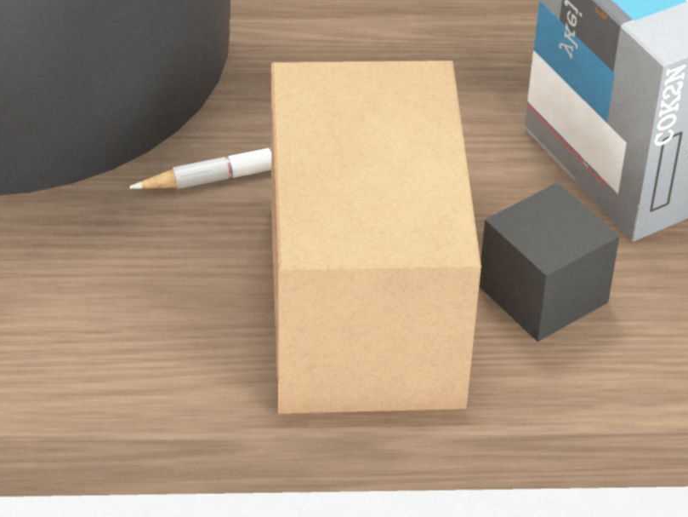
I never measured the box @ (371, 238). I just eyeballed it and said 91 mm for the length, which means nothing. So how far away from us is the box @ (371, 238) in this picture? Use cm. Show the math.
Actual span ≈ 10.7 cm
Edge pixels: (371, 61), (380, 411)
Span in the image = sqrt((380 - 371)^2 + (411 - 61)^2) = 350 px
Focal length ≈ 2000 px
Distance from the camera = focal length * actual span / span in the image = 2000 * 10.7 / 350 = 61.1 cm
